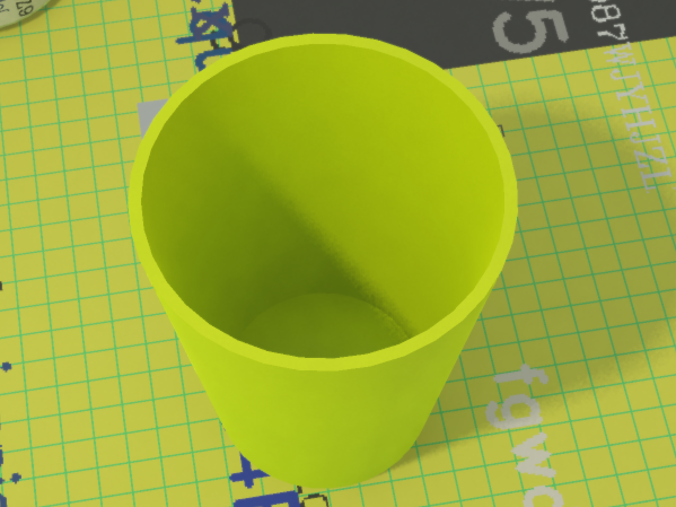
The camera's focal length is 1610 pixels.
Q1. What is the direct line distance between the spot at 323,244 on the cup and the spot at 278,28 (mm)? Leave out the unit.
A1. 101

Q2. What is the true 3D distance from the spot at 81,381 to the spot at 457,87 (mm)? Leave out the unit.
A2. 153

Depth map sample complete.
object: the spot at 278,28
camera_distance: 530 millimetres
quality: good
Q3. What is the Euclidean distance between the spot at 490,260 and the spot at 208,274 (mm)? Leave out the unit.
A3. 96

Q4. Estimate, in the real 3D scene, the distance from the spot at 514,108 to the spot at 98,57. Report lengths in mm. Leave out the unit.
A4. 136

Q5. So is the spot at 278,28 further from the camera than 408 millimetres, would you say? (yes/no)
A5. Yes.

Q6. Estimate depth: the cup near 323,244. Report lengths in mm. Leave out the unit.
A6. 459

